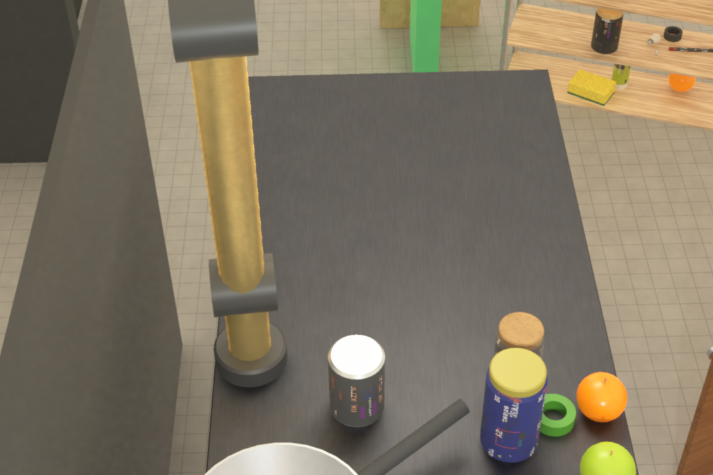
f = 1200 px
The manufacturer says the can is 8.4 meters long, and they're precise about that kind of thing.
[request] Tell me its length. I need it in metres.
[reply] 8.4 meters can't be right. It looks like about 0.13 meters.
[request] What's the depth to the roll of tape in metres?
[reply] 1.61 meters
